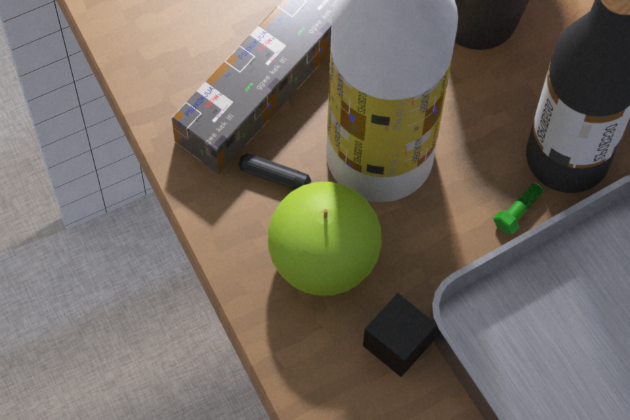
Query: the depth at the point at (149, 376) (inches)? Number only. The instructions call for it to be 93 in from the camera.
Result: 81.8
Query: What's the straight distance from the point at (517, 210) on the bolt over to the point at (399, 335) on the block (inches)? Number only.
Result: 5.2
